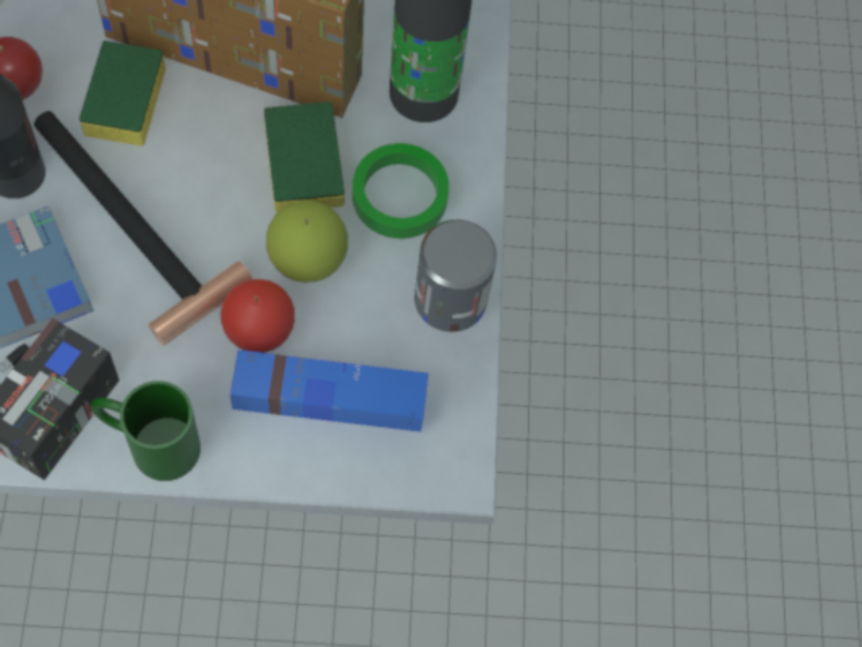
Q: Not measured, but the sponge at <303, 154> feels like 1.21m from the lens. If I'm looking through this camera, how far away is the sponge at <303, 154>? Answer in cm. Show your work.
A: Real size ~ 7.1 cm
Endpoints: (270, 161), (338, 152)
Size in pixels = sqrt((338 - 270)**2 + (161 - 152)**2) = 69 px
Focal length ~ 1510 px
Depth = focal length * real size / size in pixels = 1510 * 7.1 / 69 = 155.4 cm
